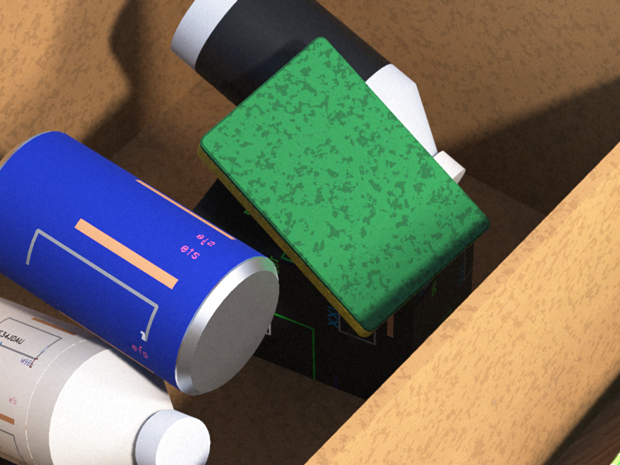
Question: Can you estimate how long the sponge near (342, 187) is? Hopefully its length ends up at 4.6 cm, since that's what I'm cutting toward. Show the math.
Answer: Depth ≈ 107.3 cm
Edges: (256, 90), (428, 282)
Size in pixels = sqrt((428 - 256)^2 + (282 - 90)^2) = 258 px
Focal length ≈ 2470 px
Physical size = depth * size in pixels / focal length = 107.3 * 258 / 2470 = 11.2 cm
